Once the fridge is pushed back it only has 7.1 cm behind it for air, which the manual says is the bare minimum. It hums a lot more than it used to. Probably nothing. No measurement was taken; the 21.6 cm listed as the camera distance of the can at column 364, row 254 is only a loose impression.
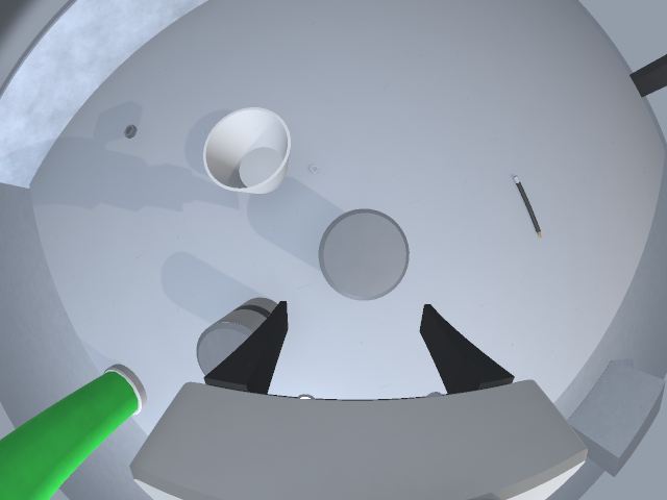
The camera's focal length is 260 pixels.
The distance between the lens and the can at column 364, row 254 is 20.2 cm.
